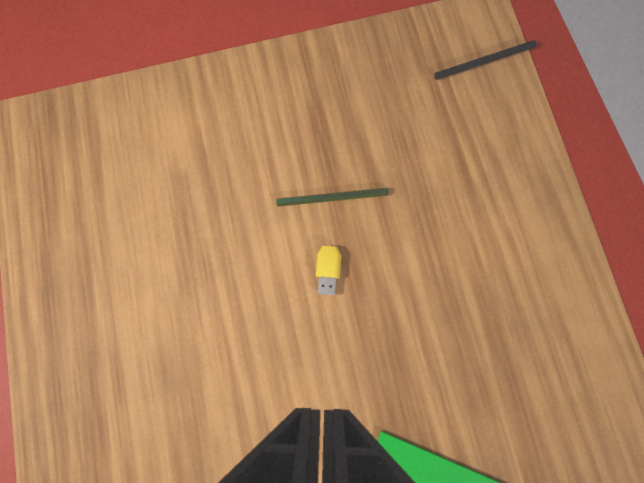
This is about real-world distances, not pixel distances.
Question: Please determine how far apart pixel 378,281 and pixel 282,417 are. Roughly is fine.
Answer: 11 cm.

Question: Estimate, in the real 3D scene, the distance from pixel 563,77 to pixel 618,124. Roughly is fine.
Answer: 95 cm.

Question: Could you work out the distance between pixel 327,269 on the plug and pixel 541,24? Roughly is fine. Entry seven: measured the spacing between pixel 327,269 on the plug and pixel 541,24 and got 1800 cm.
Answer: Roughly 26 cm. The 1800 cm figure must have the wrong number or unit.

